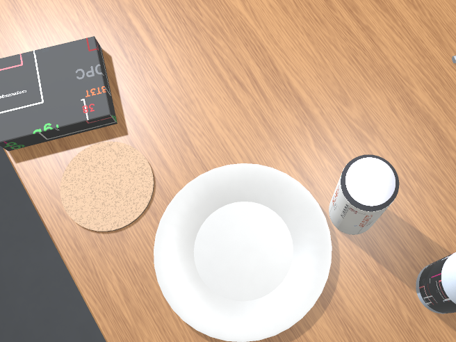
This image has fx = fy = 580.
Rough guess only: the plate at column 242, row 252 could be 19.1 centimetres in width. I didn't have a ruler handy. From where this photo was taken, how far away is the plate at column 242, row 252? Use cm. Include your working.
Actual span ~ 18.8 cm
Edge pixels: (153, 252), (331, 252)
Apparent span = 331 - 153 = 178 px
Depth = focal length * actual span / apparent span = 580 * 18.8 / 178 = 61.3 cm
